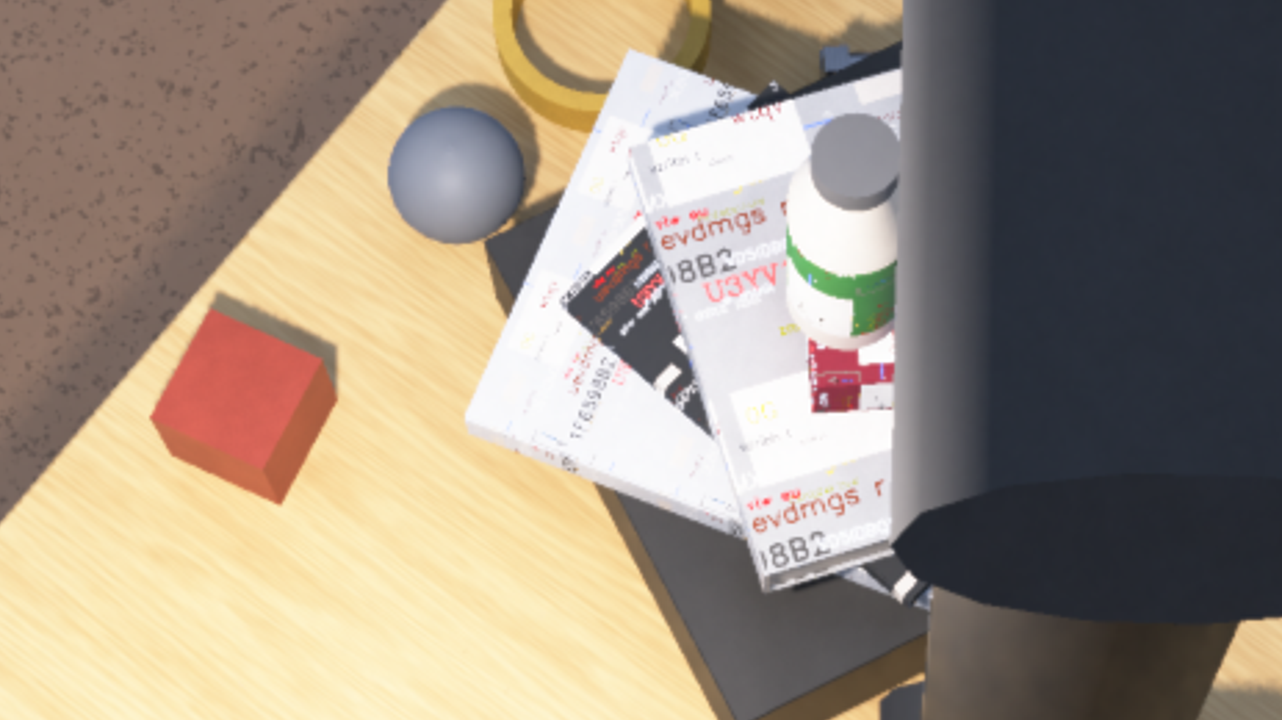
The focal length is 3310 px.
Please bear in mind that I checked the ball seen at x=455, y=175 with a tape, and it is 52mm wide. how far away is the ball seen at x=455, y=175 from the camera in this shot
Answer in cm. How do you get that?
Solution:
True size ≈ 5.2 cm, as given
Opposite edges: (389, 174), (524, 174)
Size in pixels = 524 − 389 = 135 px
Depth = focal length × true size ÷ size in pixels = 3310 × 5.2 ÷ 135 = 127.5 cm
